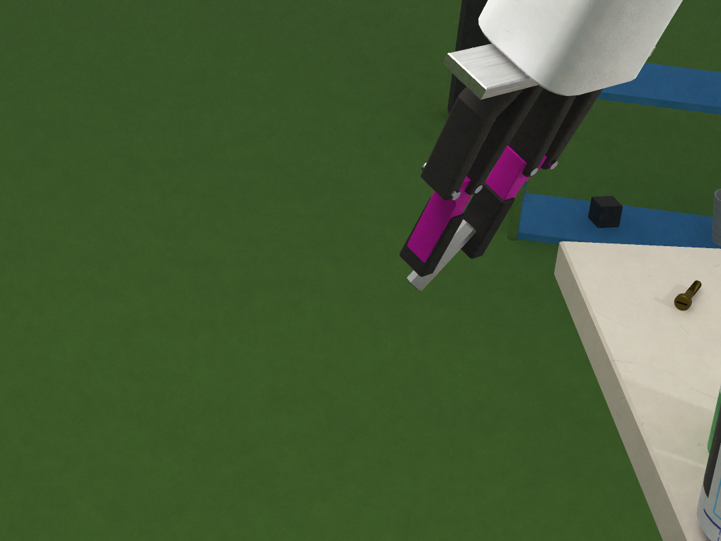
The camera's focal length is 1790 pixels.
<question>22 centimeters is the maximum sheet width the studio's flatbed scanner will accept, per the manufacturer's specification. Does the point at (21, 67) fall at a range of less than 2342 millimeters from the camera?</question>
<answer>No.</answer>
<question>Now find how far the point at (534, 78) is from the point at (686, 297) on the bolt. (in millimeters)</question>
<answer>Roughly 533 millimeters.</answer>
